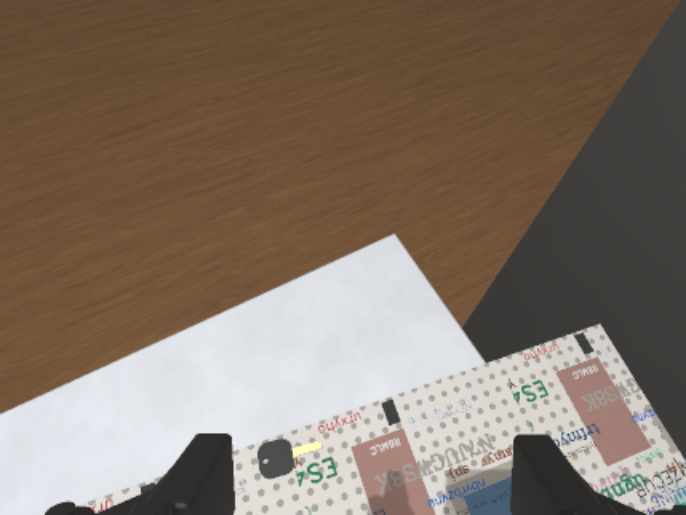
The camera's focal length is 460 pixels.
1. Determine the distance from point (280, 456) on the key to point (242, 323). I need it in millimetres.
122
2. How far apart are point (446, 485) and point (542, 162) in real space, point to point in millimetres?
1635
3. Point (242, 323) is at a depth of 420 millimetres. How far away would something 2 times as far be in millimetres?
840
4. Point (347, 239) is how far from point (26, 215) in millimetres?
1027
